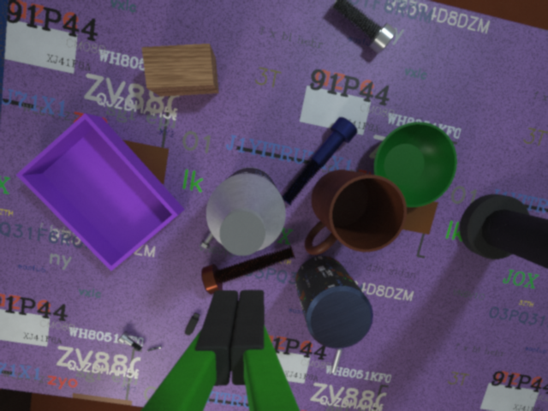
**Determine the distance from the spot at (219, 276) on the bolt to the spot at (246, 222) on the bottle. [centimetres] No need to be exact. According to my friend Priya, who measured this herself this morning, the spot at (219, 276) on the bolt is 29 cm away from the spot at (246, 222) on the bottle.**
29 cm.

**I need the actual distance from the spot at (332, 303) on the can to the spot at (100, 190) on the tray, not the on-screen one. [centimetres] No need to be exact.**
Around 41 cm.

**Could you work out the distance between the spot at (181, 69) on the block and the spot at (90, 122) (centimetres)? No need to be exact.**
Around 15 cm.

